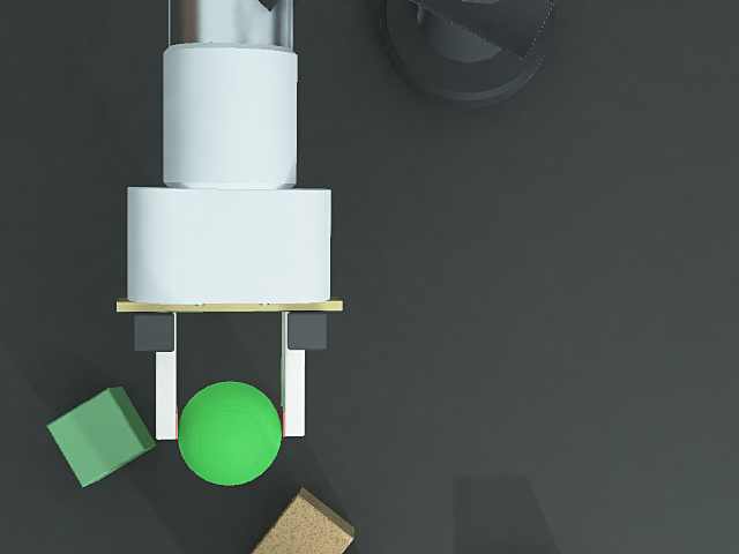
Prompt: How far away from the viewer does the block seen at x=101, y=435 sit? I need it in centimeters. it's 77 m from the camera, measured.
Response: Roughly 76.7cm. The 77 m figure must have the wrong number or unit.

